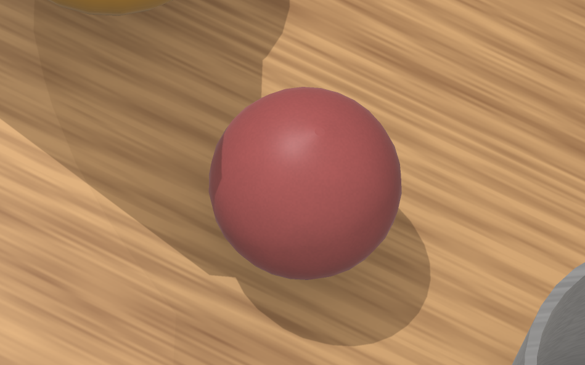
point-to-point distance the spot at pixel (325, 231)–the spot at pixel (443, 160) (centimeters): 8
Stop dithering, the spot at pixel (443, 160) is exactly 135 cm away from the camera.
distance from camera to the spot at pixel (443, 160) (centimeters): 135
